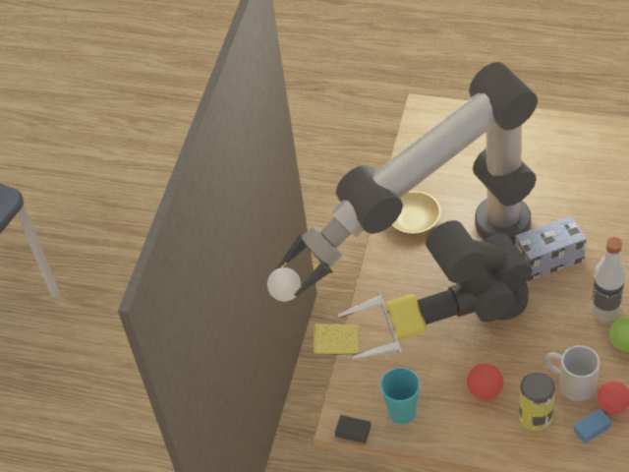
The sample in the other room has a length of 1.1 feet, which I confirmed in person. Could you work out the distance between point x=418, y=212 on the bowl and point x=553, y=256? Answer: 1.1 feet.
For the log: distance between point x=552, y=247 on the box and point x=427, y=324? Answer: 1.1 feet.
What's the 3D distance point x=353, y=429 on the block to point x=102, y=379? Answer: 4.7 feet.
